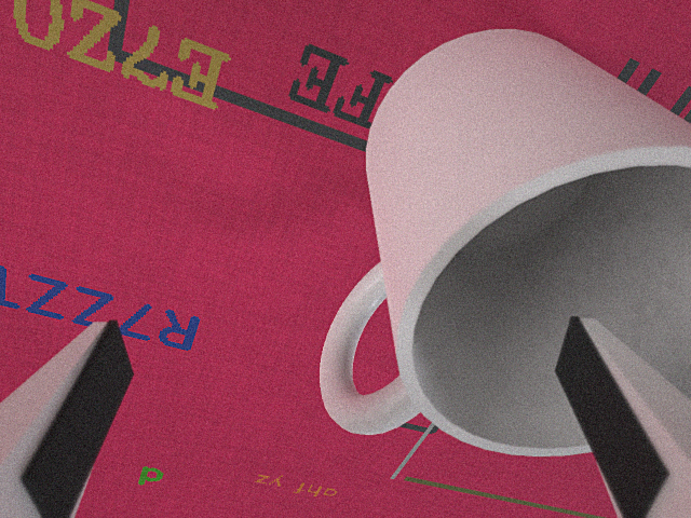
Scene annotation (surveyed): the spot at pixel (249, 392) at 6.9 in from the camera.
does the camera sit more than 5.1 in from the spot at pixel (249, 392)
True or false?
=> True.
